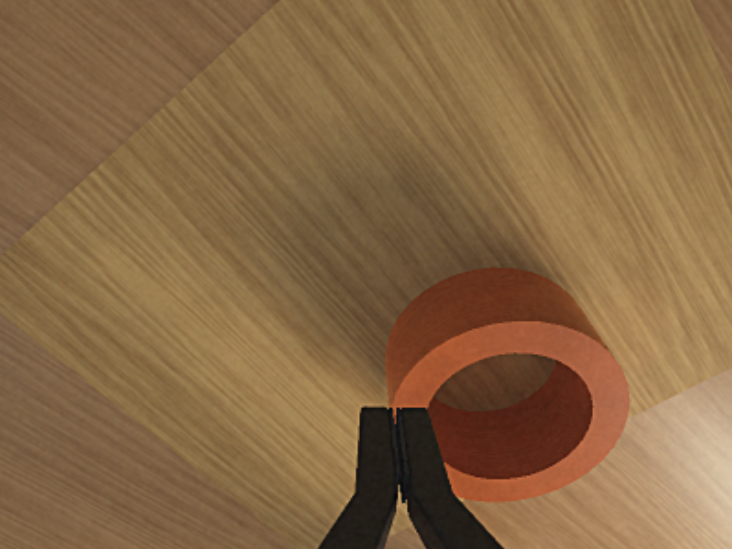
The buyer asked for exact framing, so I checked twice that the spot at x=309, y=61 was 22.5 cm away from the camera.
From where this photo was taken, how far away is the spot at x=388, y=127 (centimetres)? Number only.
23.8

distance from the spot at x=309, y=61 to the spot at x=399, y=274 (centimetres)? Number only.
10.7

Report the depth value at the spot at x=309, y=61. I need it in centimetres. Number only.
22.5

